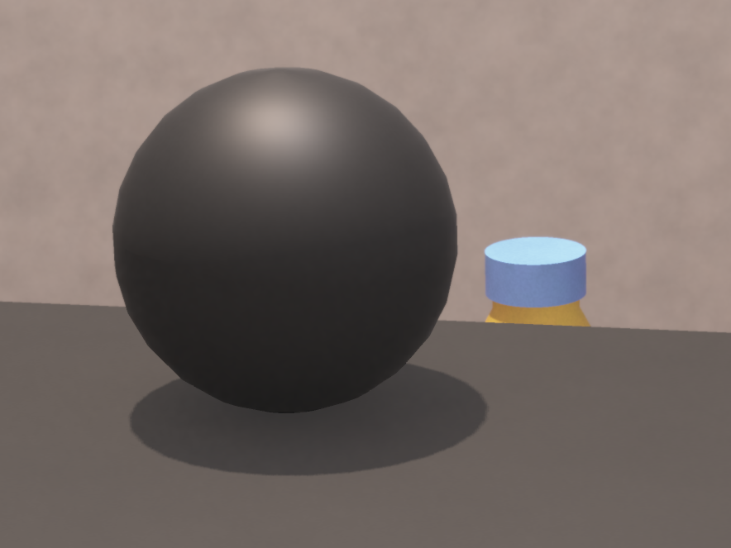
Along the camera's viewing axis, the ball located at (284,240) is 491 millimeters out.
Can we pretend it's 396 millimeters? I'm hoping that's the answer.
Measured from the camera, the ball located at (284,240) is 491 millimeters away.
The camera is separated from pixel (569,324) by 799 millimeters.
